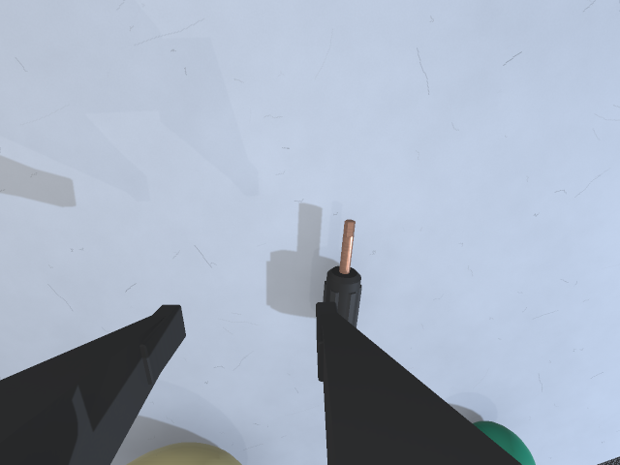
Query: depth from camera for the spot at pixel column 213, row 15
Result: approx. 14.3cm
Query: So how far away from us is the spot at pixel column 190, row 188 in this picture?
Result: approx. 17.4cm
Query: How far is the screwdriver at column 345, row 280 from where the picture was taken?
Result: approx. 17.6cm
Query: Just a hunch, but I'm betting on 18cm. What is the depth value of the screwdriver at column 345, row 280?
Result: approx. 17.6cm
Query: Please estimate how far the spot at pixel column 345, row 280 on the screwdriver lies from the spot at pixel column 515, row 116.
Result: approx. 14.9cm
